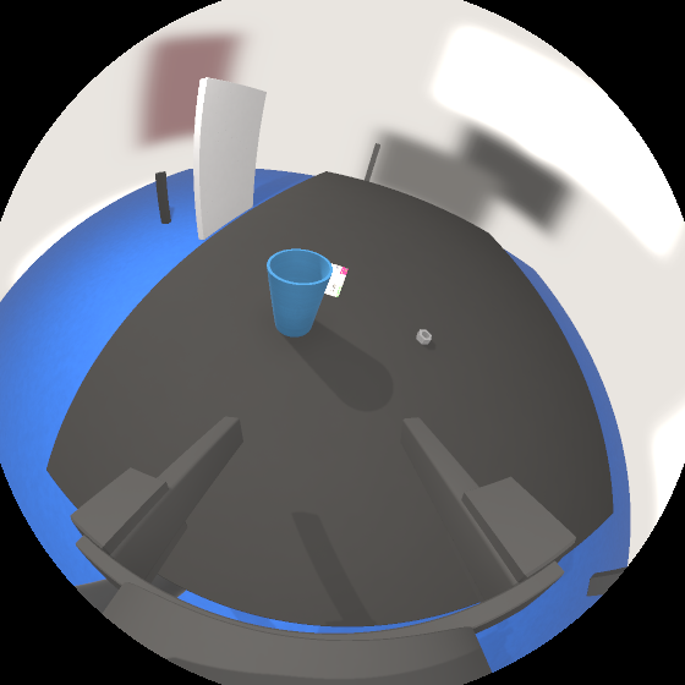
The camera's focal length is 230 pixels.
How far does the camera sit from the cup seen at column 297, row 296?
20.4 centimeters
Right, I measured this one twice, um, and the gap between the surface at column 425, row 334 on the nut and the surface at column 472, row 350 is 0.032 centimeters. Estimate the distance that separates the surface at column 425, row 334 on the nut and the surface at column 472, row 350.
Roughly 9.7 centimeters. The 0.032 centimeters figure must have the wrong number or unit.
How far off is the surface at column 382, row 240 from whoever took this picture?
50.1 centimeters
